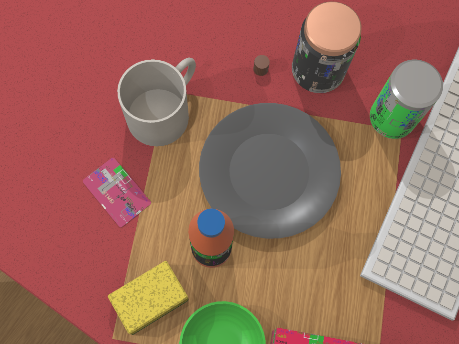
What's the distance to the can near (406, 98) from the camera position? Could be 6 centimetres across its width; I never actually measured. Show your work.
Physical size ≈ 6.4 cm
Edges: (385, 83), (425, 115)
Apparent size = √((425 − 385)² + (115 − 83)²) = 51 px
Focal length ≈ 650 px
Distance = focal length × physical size / apparent size = 650 × 6.4 / 51 = 81.6 cm
